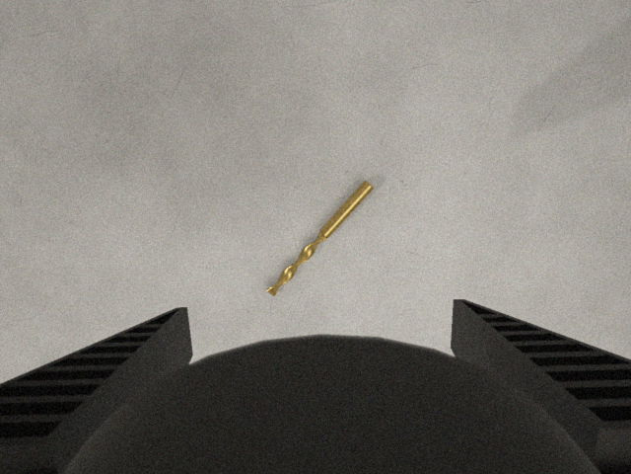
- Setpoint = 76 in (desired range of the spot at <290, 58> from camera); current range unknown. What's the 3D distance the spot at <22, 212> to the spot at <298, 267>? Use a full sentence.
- Measured in 3D, the distance from the spot at <22, 212> to the spot at <298, 267> is 6.7 in.
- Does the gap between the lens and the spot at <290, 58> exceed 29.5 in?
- No.
